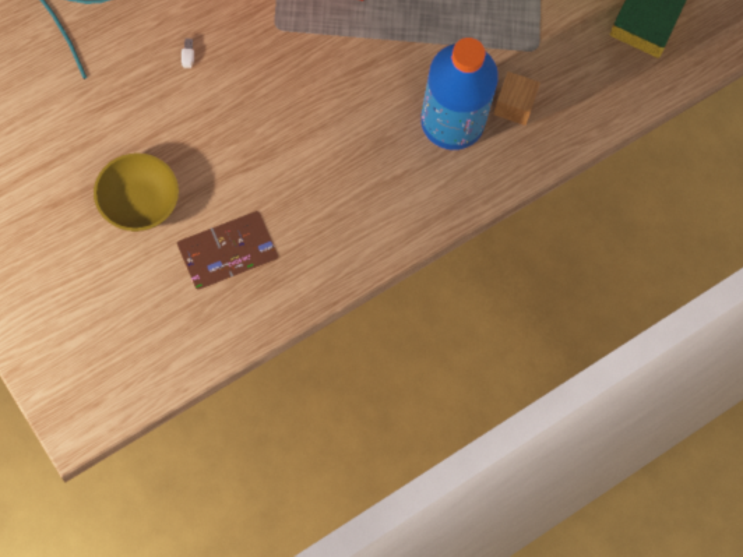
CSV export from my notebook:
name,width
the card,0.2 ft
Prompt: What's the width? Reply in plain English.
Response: I'll go with the given 0.2 ft.

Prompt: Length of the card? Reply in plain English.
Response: 0.3 ft.

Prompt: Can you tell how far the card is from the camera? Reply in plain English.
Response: That's 6.1 ft.

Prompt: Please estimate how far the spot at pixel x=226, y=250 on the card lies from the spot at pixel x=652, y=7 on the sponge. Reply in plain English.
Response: I get 1.9 ft.

